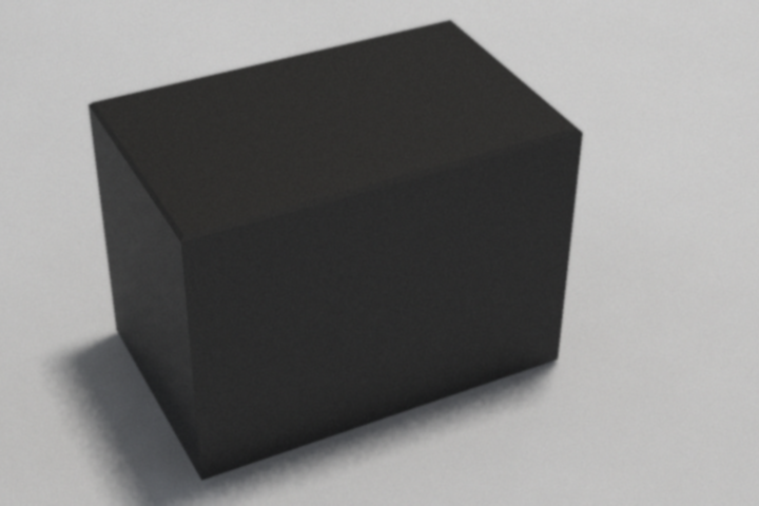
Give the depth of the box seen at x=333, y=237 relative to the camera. 25 cm
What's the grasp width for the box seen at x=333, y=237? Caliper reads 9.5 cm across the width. 9.5 cm
